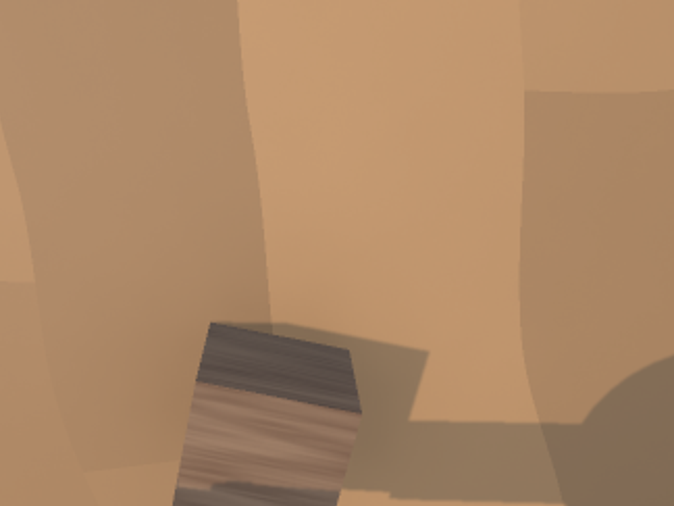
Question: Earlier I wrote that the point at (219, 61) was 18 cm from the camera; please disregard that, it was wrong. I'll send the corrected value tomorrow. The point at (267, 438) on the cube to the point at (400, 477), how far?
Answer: My estimate is 6 cm.

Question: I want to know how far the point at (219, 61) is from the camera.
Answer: The depth is 17 cm.

